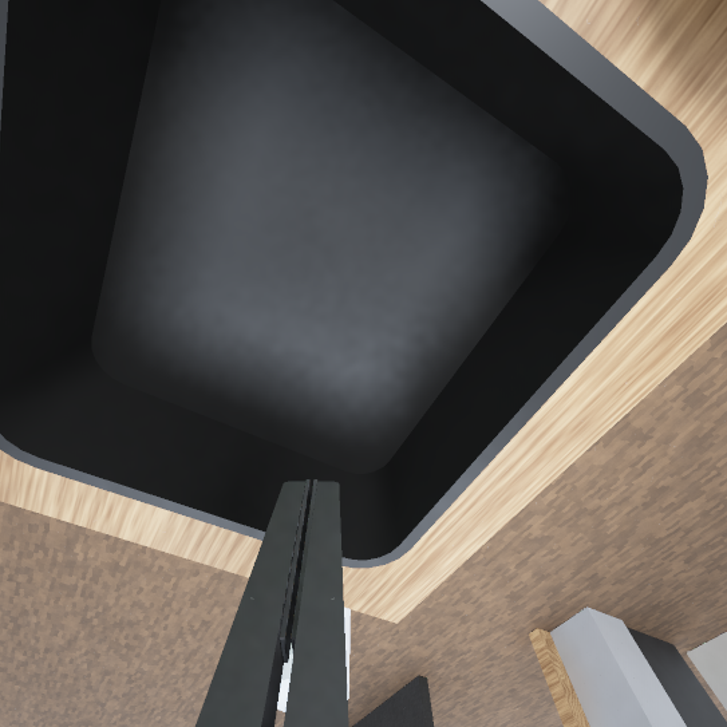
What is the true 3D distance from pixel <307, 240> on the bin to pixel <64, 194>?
Estimated: 10 cm.
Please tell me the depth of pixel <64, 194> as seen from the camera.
13.9 cm, roughly.
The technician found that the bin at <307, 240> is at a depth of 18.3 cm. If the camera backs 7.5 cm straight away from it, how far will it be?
That comes to 25.8 cm.
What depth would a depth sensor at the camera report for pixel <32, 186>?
It's 12.3 cm away.
